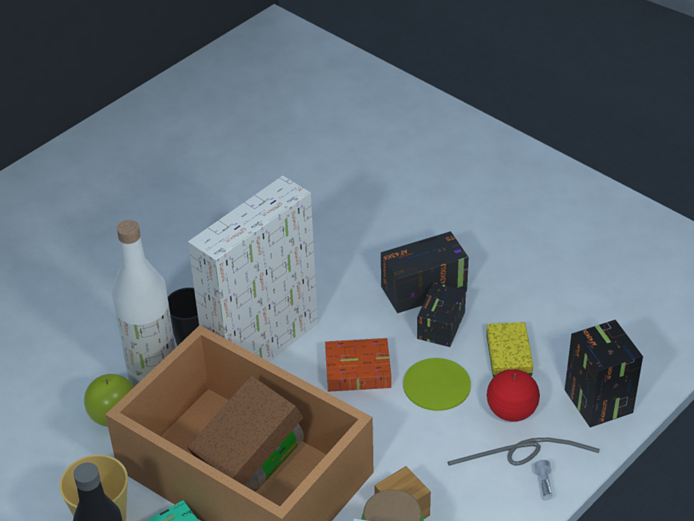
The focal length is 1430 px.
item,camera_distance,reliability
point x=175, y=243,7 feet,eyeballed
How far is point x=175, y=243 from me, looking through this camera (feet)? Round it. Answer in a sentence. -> The camera is 8 feet from point x=175, y=243.
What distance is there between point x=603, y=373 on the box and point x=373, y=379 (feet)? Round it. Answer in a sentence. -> The distance is about 1 foot.
